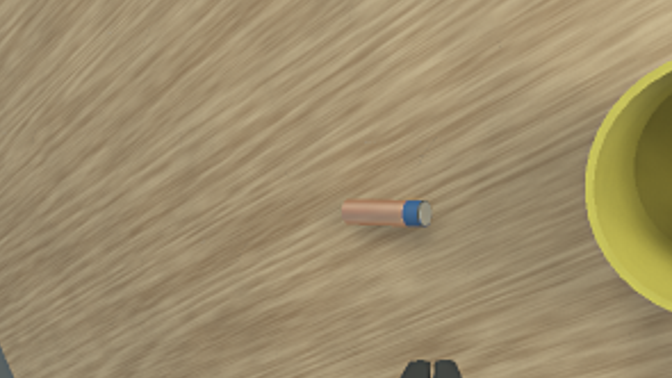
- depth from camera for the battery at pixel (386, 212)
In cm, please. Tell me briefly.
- It's about 32.8 cm away.
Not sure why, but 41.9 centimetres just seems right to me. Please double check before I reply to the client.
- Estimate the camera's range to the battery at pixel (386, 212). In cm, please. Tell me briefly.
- 32.8 cm from the camera.
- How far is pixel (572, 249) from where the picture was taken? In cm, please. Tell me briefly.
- Maybe 28.1 cm.
